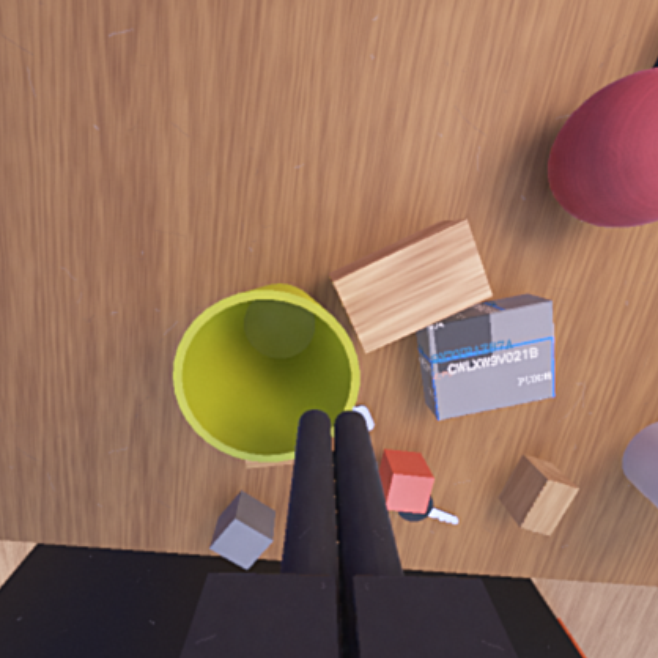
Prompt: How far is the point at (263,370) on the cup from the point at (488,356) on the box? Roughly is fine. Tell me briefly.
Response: I'd say 5 inches.

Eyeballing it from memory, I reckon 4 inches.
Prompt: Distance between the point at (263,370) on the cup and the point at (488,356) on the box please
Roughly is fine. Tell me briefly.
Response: About 5 inches, straight-line.

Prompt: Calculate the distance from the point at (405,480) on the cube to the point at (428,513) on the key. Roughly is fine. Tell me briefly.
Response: About 2 inches.

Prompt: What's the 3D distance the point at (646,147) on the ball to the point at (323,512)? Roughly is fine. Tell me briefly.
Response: About 7 inches, straight-line.

